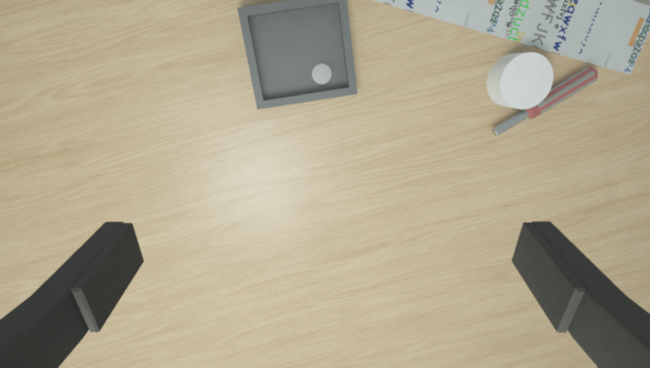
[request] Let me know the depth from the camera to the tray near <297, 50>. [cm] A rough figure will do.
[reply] Approximately 35 cm
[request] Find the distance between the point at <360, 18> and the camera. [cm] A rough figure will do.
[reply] Approximately 35 cm
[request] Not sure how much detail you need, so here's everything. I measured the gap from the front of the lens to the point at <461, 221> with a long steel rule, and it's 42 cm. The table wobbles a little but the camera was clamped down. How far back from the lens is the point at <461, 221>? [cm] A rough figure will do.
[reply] 42 cm
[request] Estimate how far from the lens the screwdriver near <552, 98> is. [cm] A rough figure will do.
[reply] Approximately 37 cm
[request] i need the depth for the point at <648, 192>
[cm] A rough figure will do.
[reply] Approximately 43 cm
